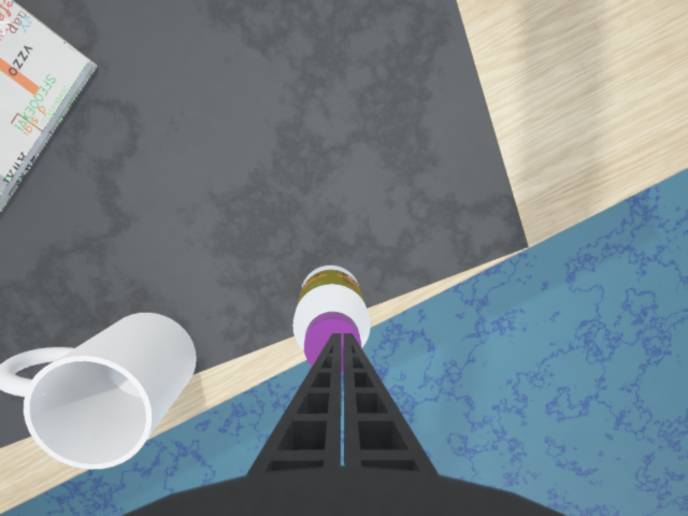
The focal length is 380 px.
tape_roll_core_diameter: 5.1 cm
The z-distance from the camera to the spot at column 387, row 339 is 97.8 cm.
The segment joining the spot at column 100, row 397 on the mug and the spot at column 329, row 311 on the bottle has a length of 19.6 cm.
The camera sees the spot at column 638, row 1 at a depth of 27 cm.
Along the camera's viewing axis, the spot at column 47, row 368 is 21.6 cm out.
